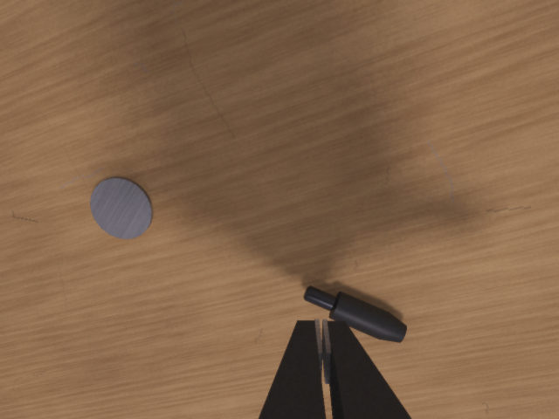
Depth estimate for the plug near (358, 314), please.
157 mm
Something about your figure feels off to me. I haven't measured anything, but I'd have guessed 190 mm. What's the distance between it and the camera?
157 mm
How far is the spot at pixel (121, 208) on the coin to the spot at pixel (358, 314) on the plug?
90 mm
